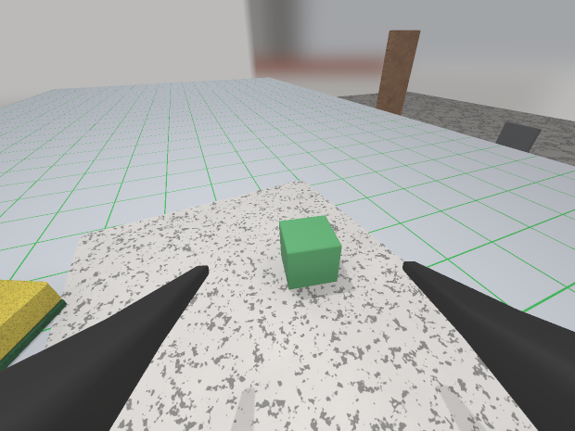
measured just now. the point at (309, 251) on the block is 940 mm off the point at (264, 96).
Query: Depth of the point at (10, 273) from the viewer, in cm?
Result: 21.5 cm
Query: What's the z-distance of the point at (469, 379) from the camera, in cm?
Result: 13.2 cm
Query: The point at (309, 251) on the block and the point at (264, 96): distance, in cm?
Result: 94 cm
